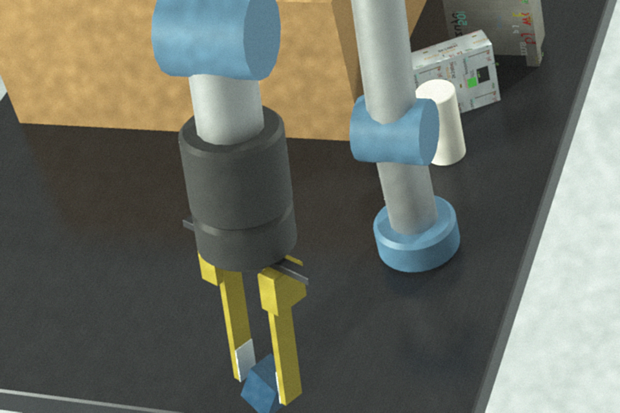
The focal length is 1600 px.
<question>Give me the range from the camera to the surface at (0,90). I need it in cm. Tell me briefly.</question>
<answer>It's about 332.2 centimeters away.</answer>
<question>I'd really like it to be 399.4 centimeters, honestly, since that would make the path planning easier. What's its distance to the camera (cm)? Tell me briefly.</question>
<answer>Maybe 332.2 centimeters.</answer>
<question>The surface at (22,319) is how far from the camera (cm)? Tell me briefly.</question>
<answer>The surface at (22,319) sits about 151.3 centimeters away.</answer>
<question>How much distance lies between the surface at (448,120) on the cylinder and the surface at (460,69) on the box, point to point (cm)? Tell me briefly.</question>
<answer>Close to 8 centimeters.</answer>
